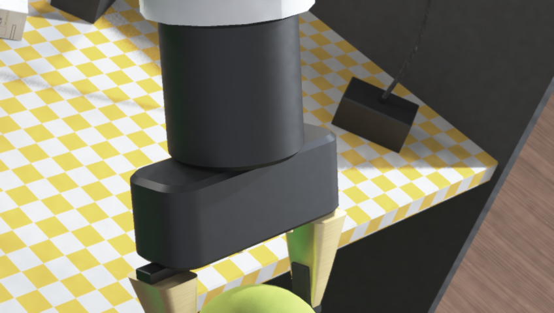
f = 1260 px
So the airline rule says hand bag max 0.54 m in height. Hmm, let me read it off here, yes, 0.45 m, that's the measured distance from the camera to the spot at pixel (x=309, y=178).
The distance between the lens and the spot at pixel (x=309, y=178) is 0.45 m.
